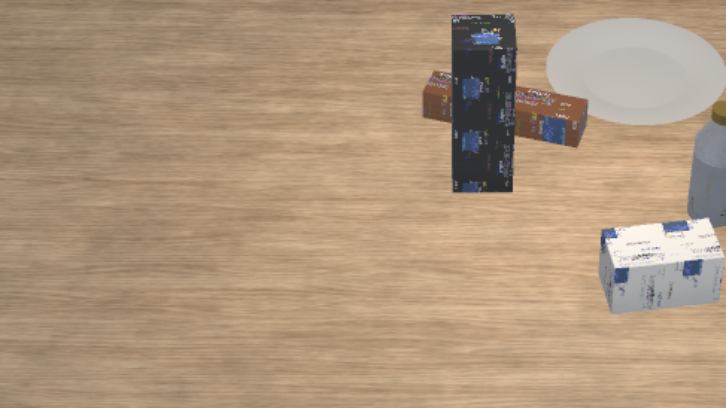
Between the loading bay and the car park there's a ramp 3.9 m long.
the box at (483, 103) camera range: 2 m.
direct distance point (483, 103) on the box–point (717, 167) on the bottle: 0.3 m.
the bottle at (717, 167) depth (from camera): 1.9 m.
